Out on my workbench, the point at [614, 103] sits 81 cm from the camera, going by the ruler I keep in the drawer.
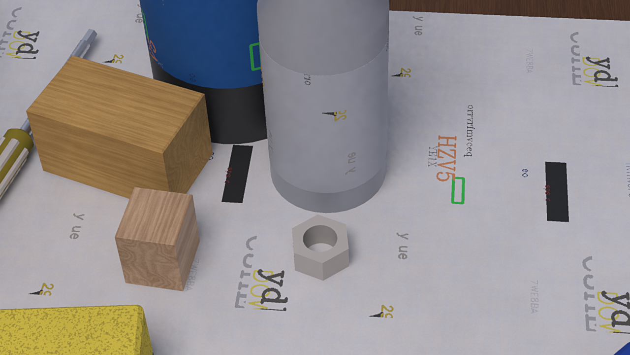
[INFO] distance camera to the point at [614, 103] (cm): 81
